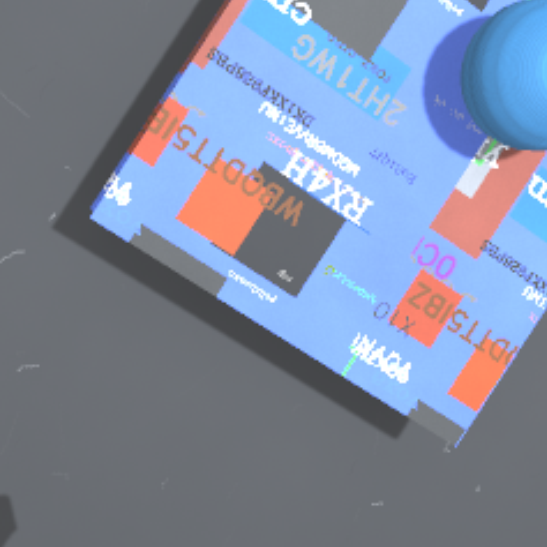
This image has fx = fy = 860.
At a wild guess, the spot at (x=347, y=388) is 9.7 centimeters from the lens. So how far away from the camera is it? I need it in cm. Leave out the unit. 28.9
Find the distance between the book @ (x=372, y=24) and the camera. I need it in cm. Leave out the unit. 23.7
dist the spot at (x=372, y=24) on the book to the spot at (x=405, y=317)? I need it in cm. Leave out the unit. 8.4
